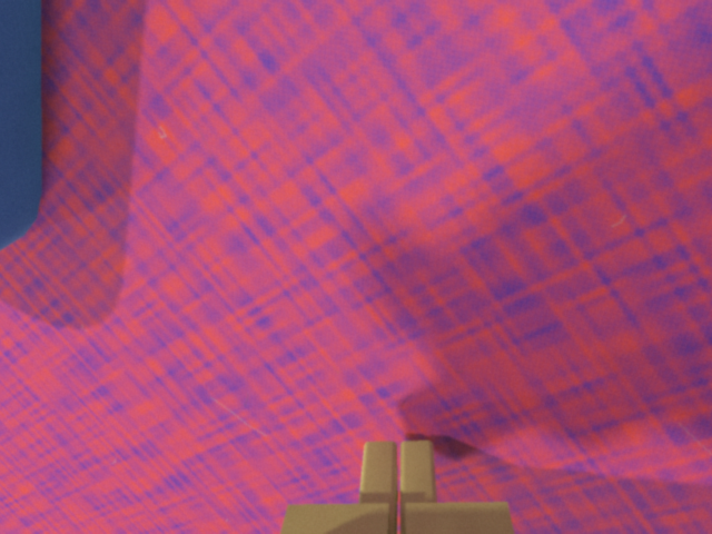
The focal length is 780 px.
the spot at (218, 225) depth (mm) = 150
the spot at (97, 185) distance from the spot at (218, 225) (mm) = 28
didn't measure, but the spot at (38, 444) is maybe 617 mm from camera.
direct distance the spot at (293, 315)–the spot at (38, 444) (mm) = 110
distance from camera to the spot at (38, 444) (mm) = 223
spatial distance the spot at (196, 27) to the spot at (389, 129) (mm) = 36
